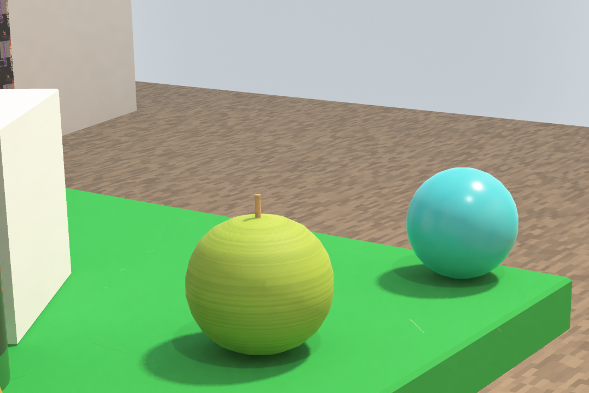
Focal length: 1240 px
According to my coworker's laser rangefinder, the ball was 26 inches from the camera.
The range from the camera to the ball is 26 inches.
